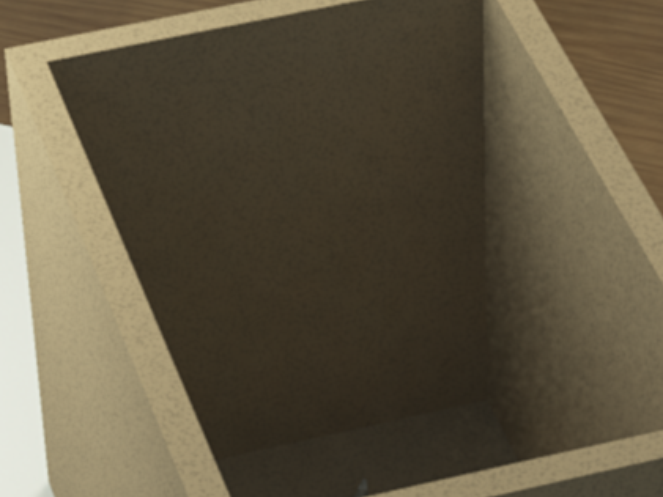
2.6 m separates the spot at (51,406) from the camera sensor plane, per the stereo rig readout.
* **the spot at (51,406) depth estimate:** 2.6 m.
